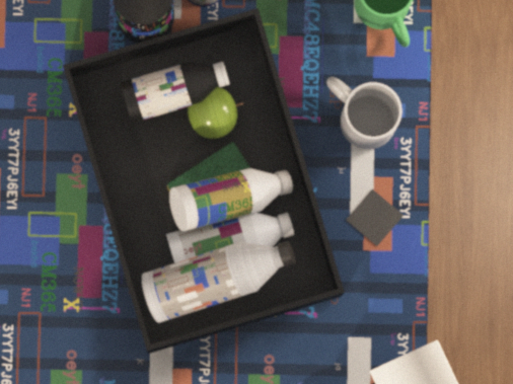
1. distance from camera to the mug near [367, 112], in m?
About 3.36 m
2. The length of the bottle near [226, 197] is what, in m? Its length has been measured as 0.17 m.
0.17 m
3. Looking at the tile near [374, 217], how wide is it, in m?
About 0.06 m
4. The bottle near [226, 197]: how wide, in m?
About 0.06 m
